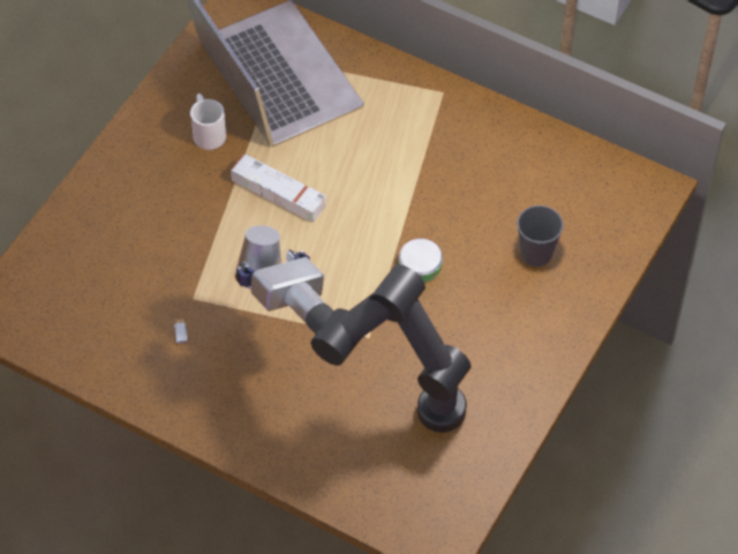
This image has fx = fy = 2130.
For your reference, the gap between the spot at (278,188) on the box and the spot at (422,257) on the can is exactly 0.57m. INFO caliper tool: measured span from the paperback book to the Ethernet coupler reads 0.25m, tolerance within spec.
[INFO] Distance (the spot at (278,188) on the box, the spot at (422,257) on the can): 0.57m
